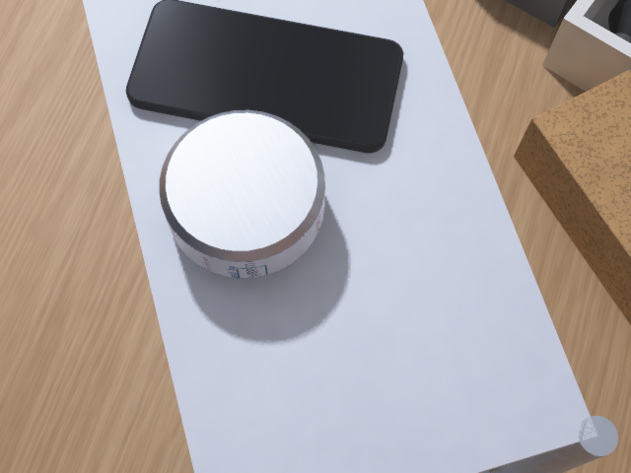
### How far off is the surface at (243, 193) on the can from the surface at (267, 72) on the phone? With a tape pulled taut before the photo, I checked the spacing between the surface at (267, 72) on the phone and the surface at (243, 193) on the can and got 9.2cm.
9.2cm

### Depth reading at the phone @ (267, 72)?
Depth: 50.2cm.

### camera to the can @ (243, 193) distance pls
44.6cm.

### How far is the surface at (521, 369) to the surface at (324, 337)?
10.2cm

